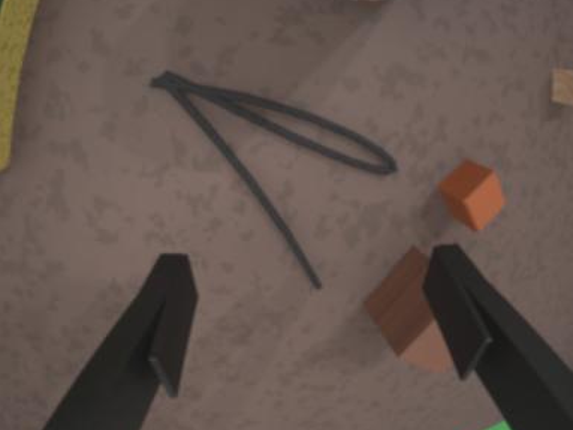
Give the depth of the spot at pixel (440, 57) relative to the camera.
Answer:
Approx. 16.3 cm
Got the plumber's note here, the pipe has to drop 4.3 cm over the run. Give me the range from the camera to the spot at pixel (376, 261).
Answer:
Approx. 20.6 cm
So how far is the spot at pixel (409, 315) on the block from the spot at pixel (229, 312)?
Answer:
Approx. 10.6 cm
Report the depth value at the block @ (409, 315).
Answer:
Approx. 18.1 cm
